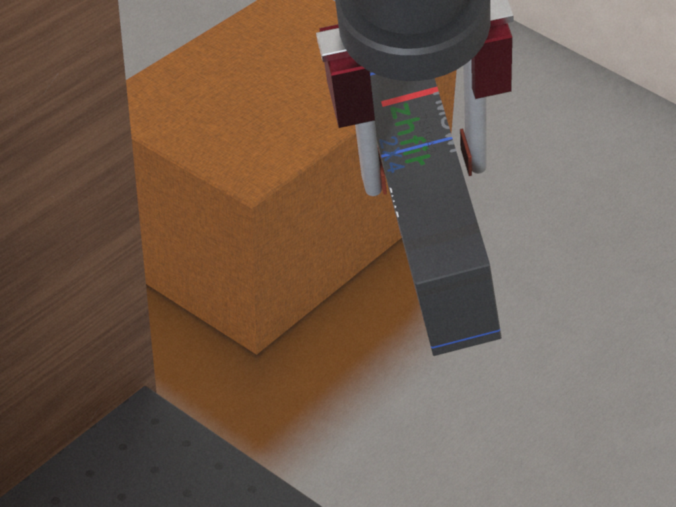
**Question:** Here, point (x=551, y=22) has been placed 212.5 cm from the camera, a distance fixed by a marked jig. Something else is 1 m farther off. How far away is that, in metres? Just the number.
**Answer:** 3.125

